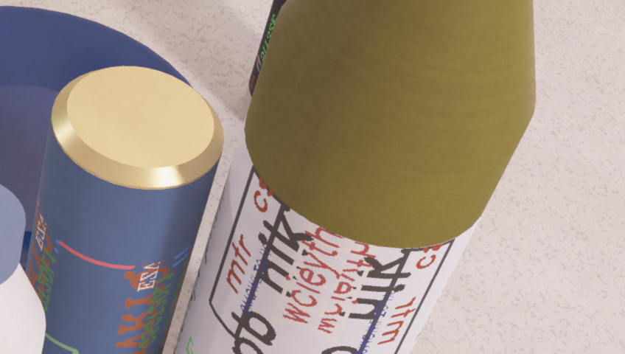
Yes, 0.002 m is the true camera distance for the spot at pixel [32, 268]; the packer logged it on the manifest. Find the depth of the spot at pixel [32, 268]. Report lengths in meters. It looks closer to 0.41 m, so I'd double-check that 0.002 m.
